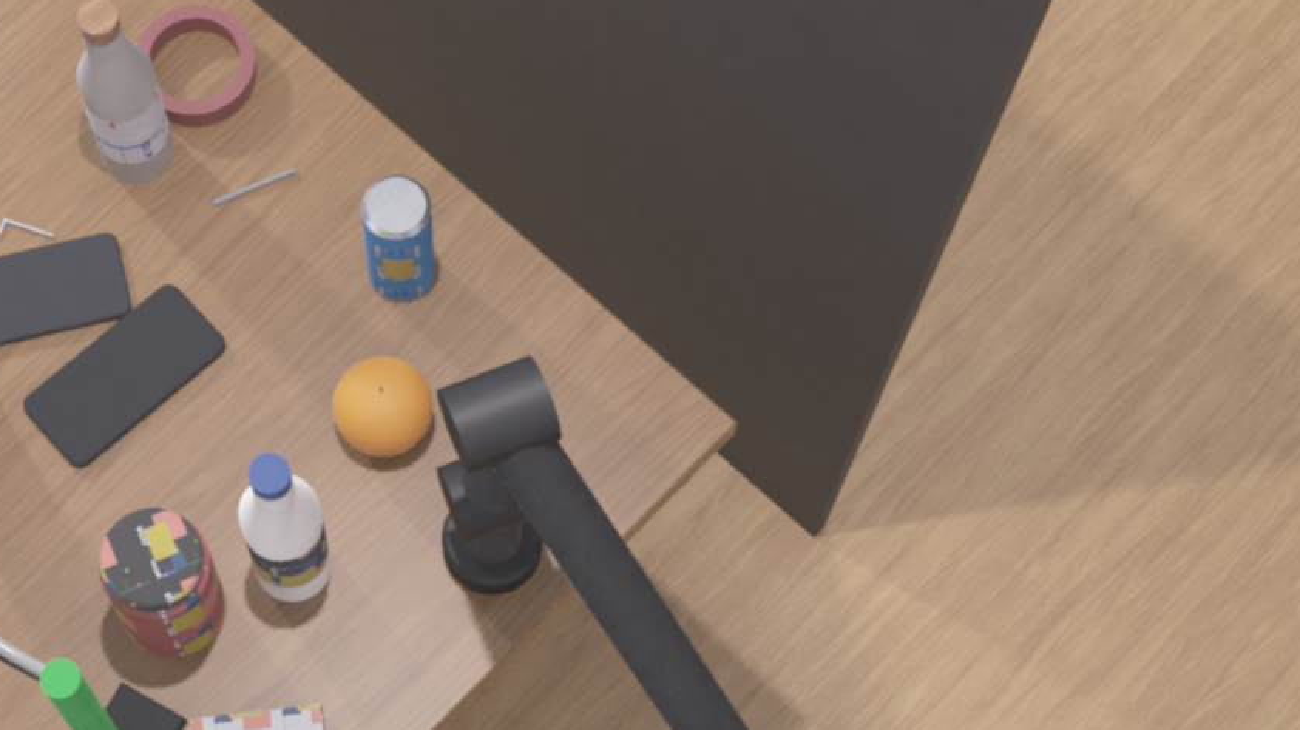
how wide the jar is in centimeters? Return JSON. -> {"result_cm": 8}
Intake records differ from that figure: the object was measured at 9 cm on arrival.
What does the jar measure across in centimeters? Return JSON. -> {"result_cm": 9}
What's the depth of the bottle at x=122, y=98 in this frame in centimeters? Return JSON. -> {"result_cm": 227}
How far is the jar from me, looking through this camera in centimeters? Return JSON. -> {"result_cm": 215}
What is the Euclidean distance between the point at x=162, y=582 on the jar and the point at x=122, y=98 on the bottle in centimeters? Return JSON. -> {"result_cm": 45}
